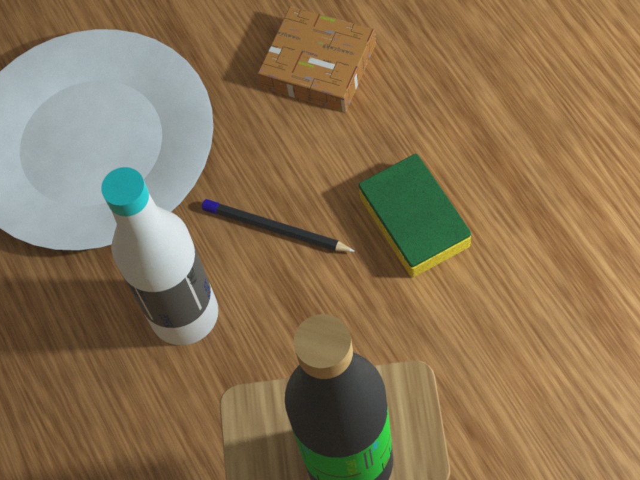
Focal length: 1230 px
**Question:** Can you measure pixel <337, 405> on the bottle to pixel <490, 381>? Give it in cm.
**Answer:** 34.8 cm

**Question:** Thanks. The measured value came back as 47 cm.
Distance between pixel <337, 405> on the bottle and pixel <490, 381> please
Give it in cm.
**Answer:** 47 cm

